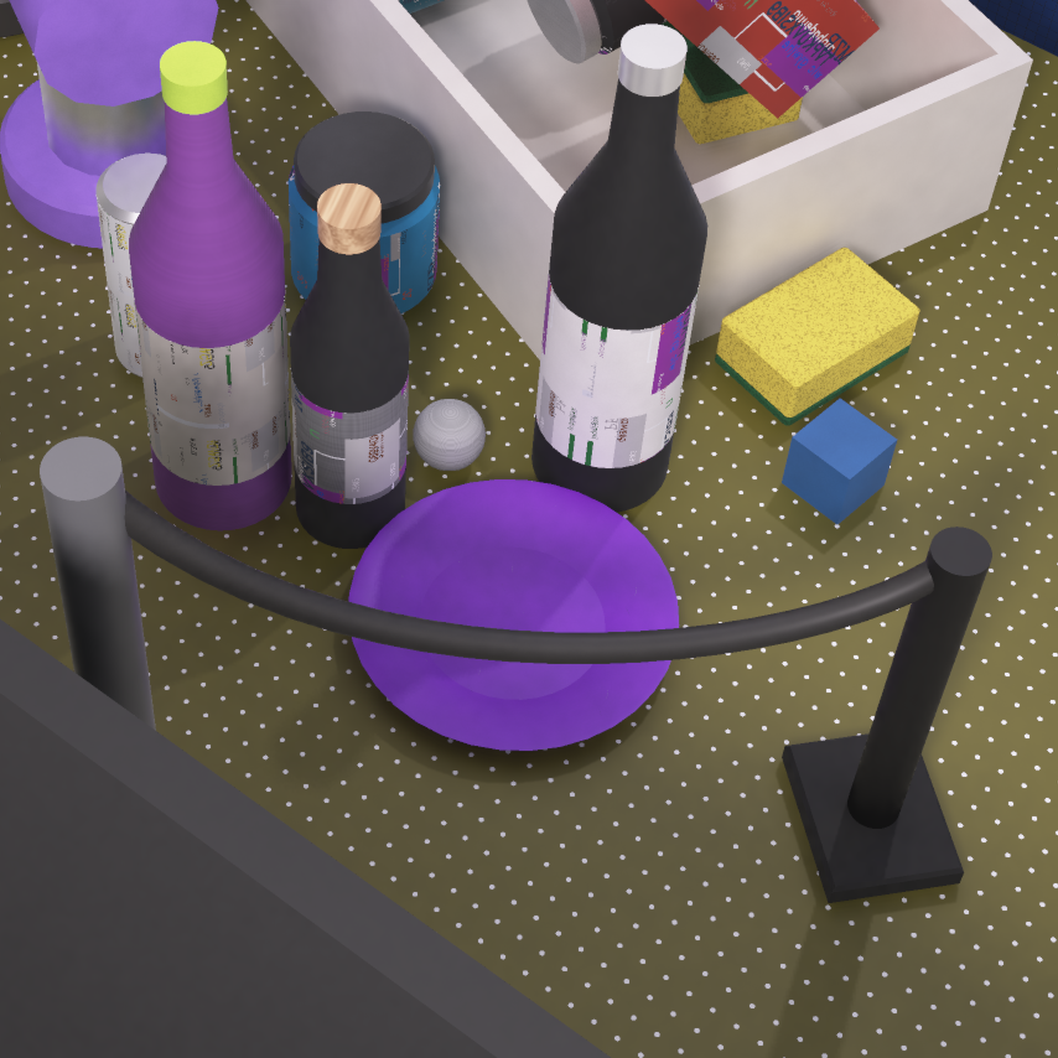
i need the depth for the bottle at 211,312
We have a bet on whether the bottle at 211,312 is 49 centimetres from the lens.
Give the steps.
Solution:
Physical span ≈ 7.4 cm
Opposite edges: (133, 288), (284, 282)
Span in pixels = √((284 − 133)² + (288 − 282)²) = 151 px
Focal length ≈ 2360 px
Distance = focal length × physical span ÷ span in pixels = 2360 × 7.4 ÷ 151 = 115.7 cm
